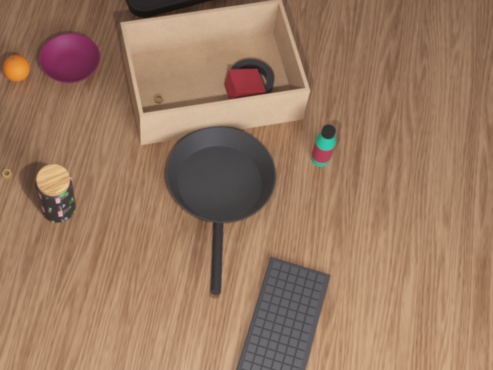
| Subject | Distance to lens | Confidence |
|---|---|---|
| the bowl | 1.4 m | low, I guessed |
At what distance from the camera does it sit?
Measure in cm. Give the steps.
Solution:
True size: about 14.3 cm
Edges: (39, 58), (100, 58)
Size in pixels = 100 - 39 = 61 px
Focal length: about 950 px
Distance = focal length * true size / size in pixels = 950 * 14.3 / 61 = 222.7 cm
